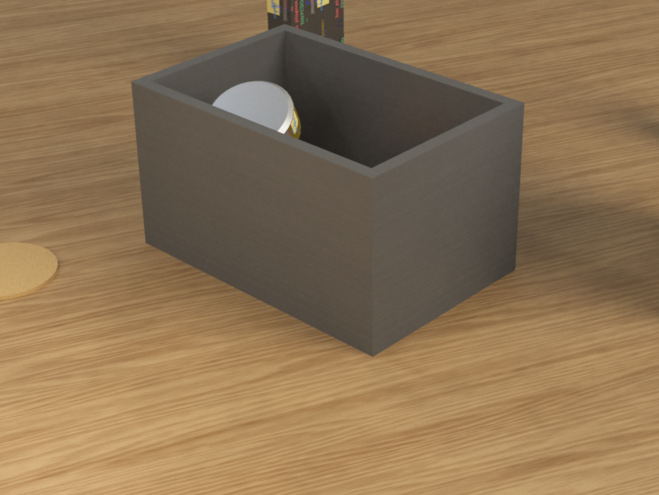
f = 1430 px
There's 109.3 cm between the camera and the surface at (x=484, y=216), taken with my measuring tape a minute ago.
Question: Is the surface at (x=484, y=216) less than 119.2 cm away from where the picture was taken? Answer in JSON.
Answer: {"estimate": true}

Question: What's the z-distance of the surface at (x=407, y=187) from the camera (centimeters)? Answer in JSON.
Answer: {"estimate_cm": 100.8}

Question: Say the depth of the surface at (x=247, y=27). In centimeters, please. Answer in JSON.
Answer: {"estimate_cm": 164.7}

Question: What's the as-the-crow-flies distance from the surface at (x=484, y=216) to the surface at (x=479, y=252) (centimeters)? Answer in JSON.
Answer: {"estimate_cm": 3}

